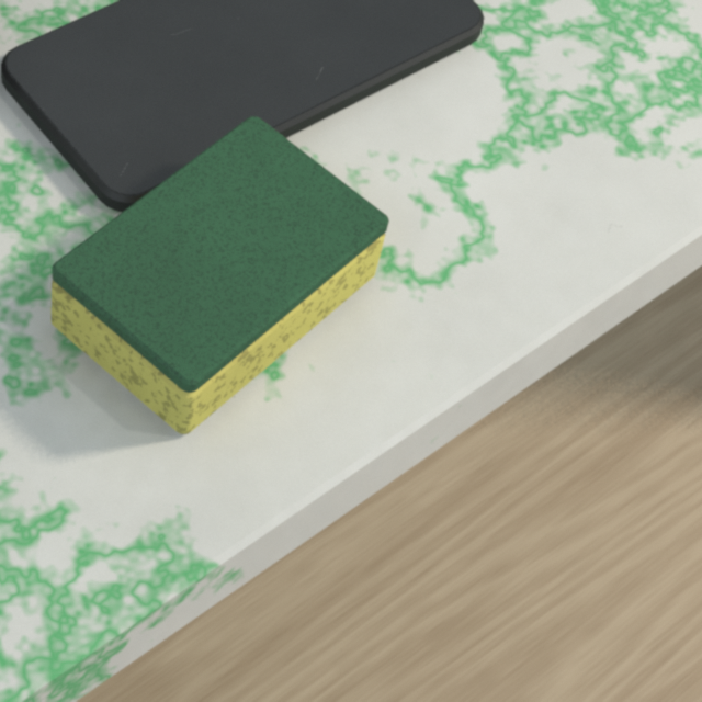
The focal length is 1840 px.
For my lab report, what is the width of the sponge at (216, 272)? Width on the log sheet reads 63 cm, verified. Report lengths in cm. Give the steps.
63 cm can't be right, so I'll go by the picture.
Distance from the camera: about 55.7 cm
Edges: (152, 190), (286, 349)
Size in the image = sqrt((286 - 152)^2 + (349 - 190)^2) = 208 px
Physical size = distance from the camera * size in the image / focal length = 55.7 * 208 / 1840 = 6.3 cm
